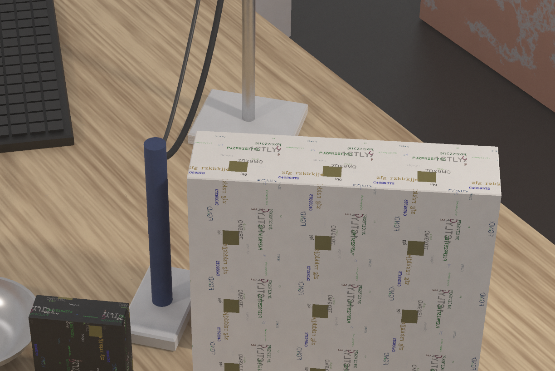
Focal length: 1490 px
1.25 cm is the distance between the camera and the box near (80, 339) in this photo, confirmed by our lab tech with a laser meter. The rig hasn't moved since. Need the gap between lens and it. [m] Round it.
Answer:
Roughly 1.25 metres. The 1.25 cm figure must have the wrong number or unit.
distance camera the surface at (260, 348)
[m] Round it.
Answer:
1.13 metres
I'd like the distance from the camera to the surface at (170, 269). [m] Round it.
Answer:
1.34 metres
